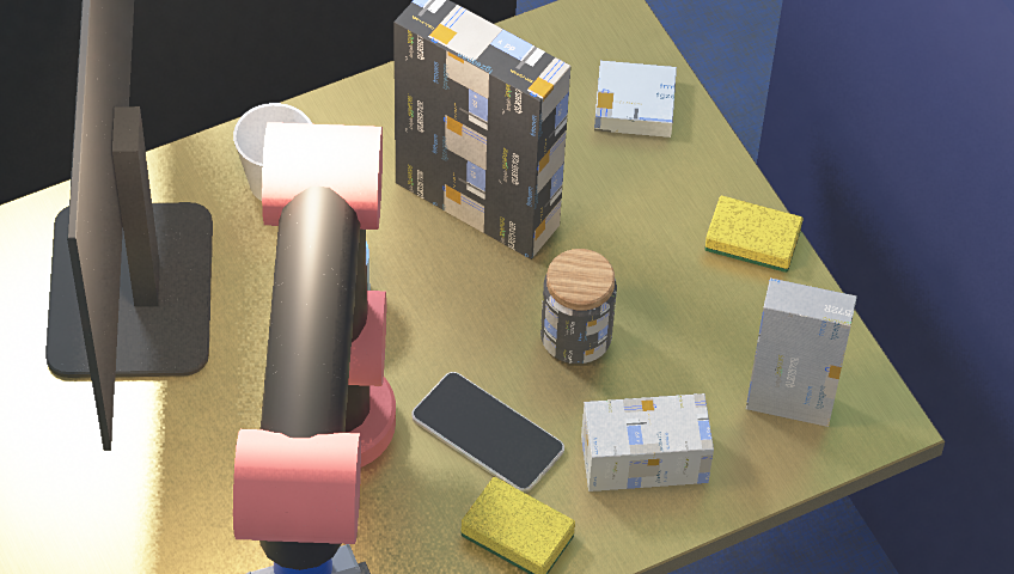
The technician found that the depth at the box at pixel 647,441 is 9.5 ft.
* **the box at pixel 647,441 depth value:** 9.5 ft.
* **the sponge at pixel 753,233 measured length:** 0.3 ft.
